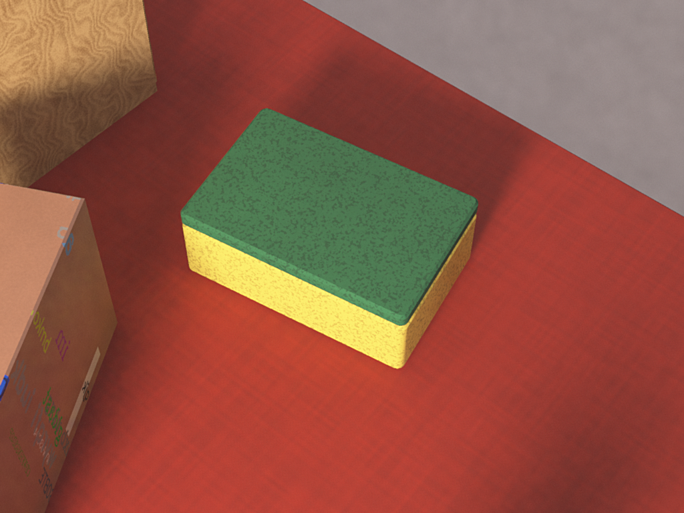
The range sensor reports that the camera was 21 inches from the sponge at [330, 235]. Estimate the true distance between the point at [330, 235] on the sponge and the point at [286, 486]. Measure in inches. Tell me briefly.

Straight-line distance, the point at [330, 235] on the sponge to the point at [286, 486]: 4.2 inches.

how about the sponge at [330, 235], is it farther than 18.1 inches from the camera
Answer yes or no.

yes

